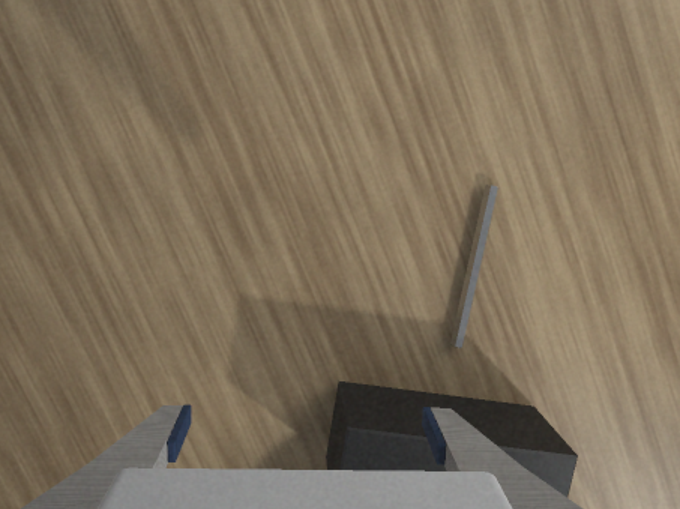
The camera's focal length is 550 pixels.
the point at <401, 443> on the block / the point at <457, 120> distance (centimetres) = 13.3
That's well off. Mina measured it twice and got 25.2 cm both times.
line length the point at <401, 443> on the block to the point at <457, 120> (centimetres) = 25.2
